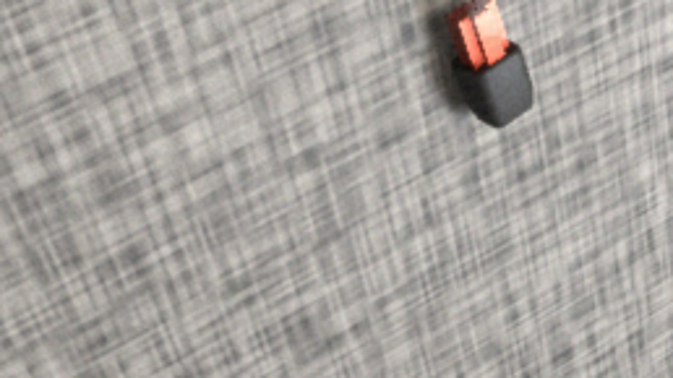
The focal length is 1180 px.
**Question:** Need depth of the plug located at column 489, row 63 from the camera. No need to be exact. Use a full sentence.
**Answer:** The distance from the camera to the plug located at column 489, row 63 is 31 centimetres.

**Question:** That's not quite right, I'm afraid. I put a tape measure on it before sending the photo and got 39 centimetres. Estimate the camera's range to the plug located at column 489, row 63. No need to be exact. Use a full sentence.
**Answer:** In camera coordinates, the plug located at column 489, row 63 has a depth of 39 centimetres.

